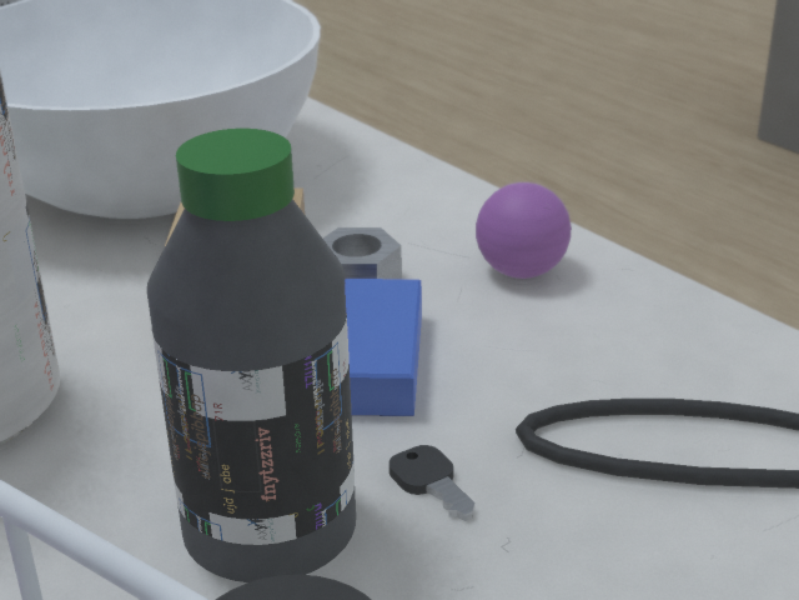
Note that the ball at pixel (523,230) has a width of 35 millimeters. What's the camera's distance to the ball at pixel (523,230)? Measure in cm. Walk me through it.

Real size = 3.5 cm (given)
Edge pixels: (476, 230), (571, 230)
Size in the image = 571 - 476 = 95 px
Focal length ≈ 1200 px
Depth = focal length × real size / size in the image = 1200 × 3.5 / 95 = 44.2 cm
